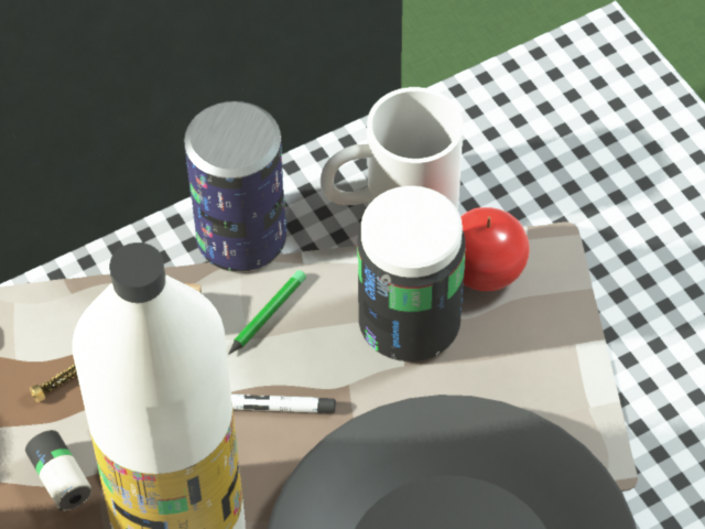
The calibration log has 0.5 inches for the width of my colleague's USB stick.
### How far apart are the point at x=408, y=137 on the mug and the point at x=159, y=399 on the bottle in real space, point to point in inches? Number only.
16.6

